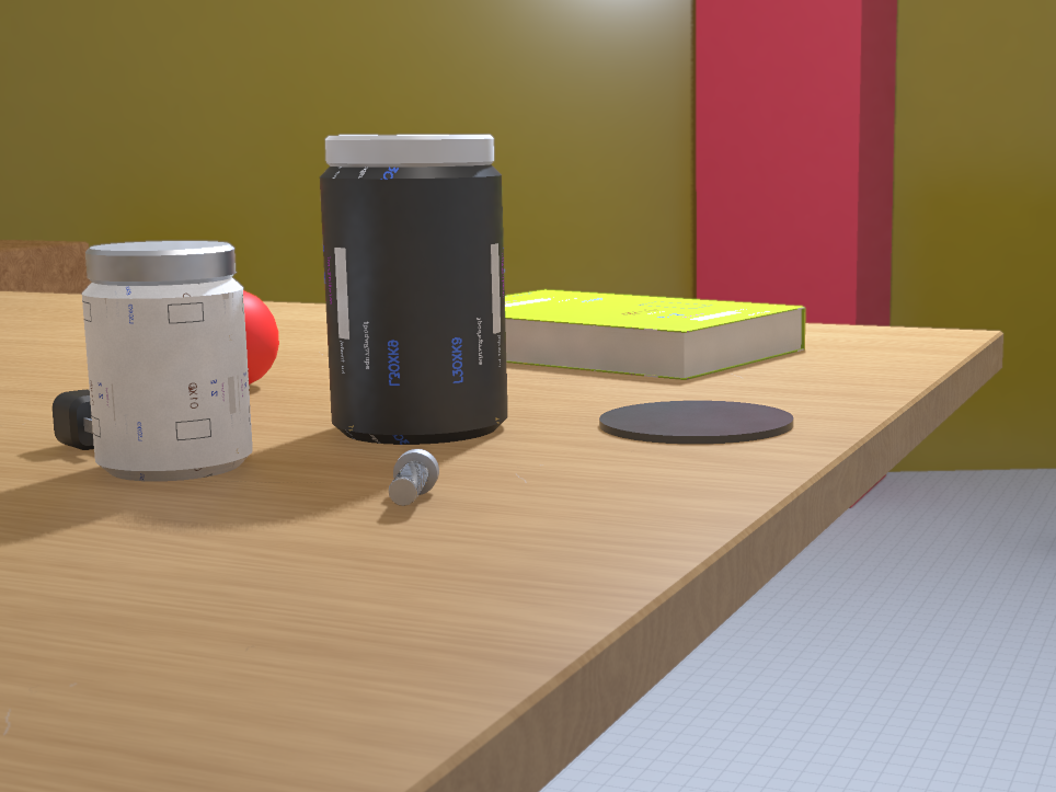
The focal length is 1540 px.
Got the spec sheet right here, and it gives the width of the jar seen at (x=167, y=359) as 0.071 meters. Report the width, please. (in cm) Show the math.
Actual span ≈ 7.1 cm, as given
No estimate is needed, so the answer is 7.1 cm.
